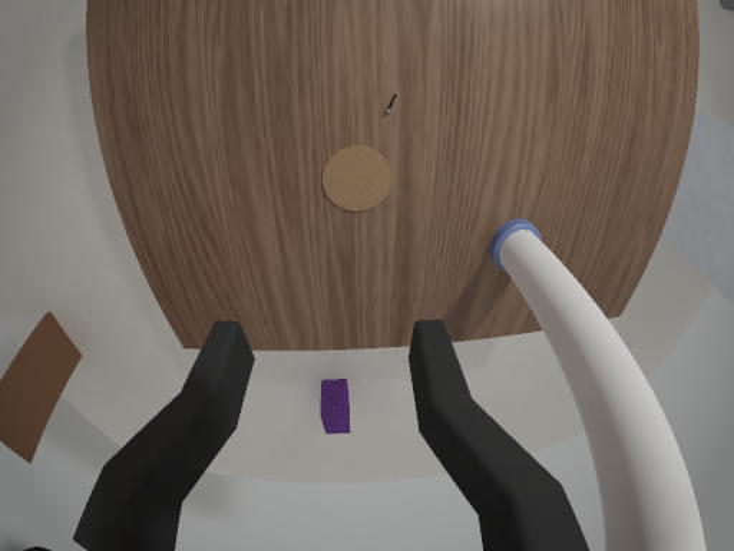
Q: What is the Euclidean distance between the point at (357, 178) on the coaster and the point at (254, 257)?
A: 0.197 metres.
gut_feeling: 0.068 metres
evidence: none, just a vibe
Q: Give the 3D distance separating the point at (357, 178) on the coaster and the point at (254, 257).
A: 0.197 metres.
